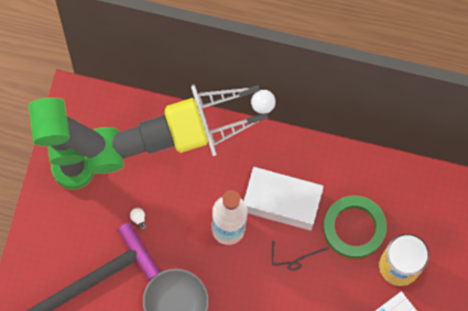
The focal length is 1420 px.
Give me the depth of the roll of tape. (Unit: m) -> I'd estimate 2.58 meters.
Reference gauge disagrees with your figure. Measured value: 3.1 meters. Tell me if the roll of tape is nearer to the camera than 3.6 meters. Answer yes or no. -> yes
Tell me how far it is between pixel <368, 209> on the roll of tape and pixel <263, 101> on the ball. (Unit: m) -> Straight line: 0.41 meters.
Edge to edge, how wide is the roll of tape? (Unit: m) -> 0.14 meters wide.
